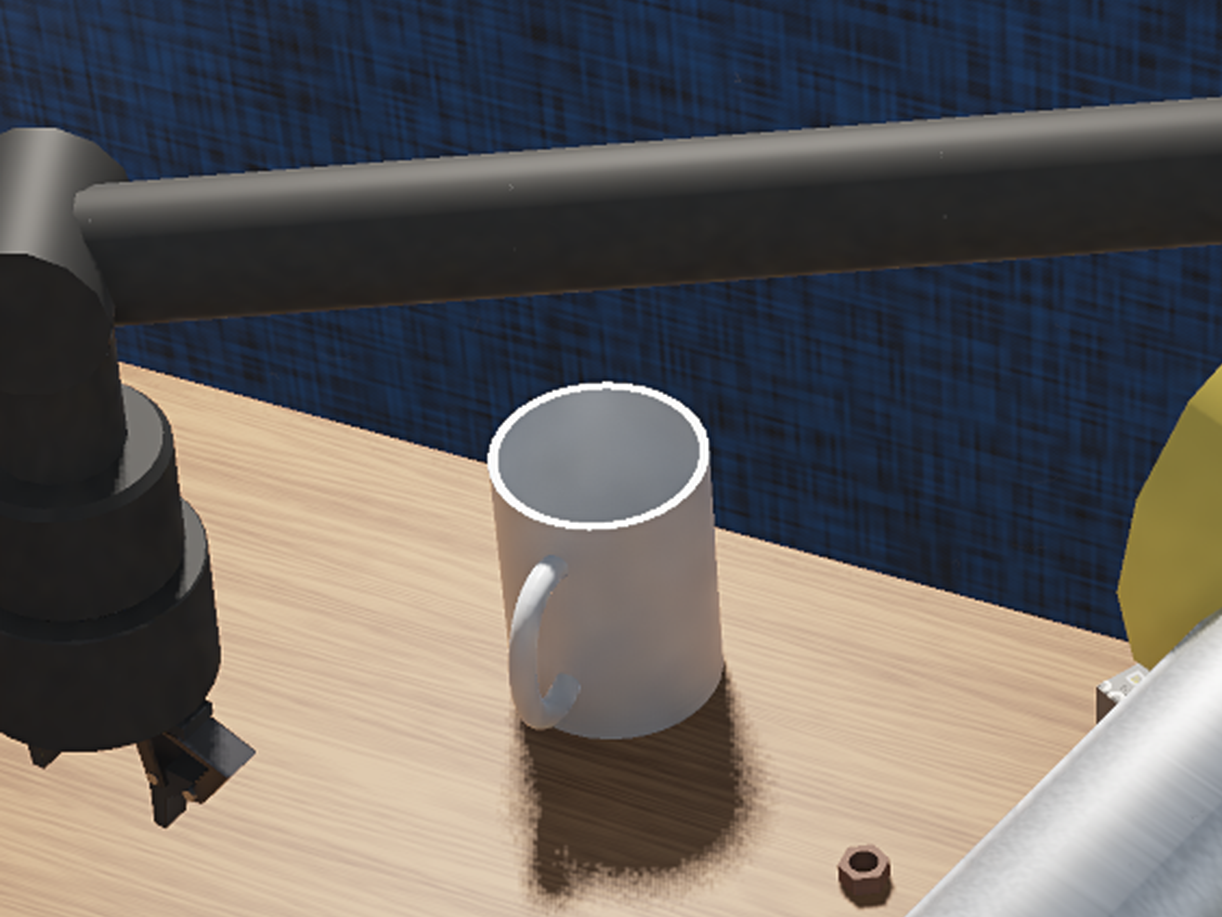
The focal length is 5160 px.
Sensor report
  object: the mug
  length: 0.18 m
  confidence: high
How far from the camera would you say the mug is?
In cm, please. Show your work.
Actual span ≈ 18.0 cm, as given
Edges: (591, 384), (625, 737)
Span in pixels = sqrt((625 - 591)^2 + (737 - 384)^2) = 355 px
Distance from the camera = focal length * actual span / span in pixels = 5160 * 18.0 / 355 = 261.6 cm
